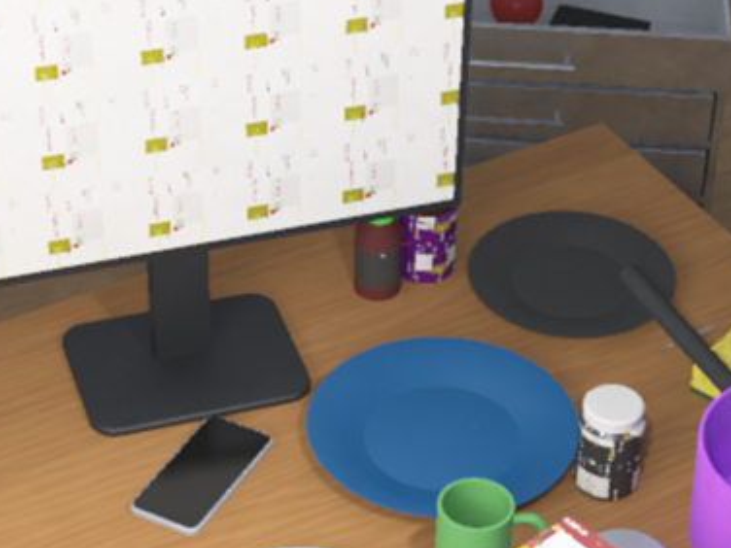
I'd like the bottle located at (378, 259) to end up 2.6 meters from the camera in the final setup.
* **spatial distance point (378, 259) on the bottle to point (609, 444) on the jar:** 0.37 meters
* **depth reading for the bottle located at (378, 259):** 2.41 meters
